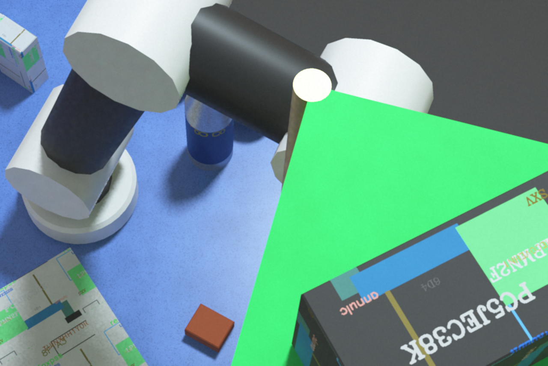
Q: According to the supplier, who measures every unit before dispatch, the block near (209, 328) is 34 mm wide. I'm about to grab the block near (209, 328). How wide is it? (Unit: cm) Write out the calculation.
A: Physical size = 3.4 cm (as stated)
There's nothing to calculate: the width is 3.4 cm.
